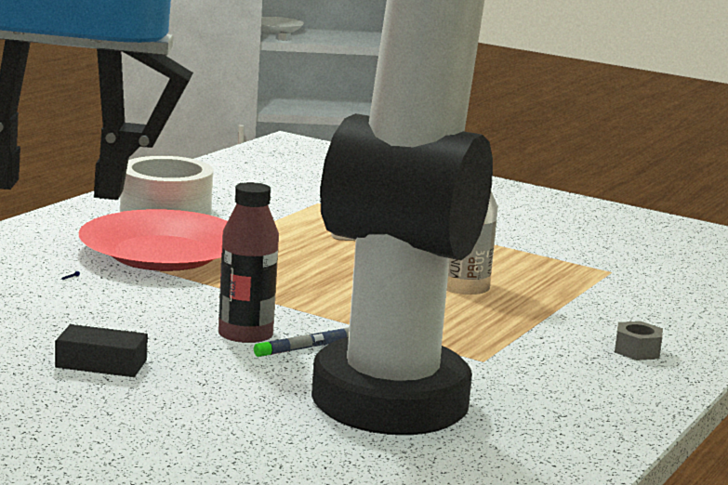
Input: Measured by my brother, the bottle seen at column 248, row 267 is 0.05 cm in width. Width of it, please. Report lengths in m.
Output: I think there's been a mix-up: it looks like 0.05 metres, not 0.05 cm.
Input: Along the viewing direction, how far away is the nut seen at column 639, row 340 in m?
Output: It's roughly 1.3 metres from the lens.
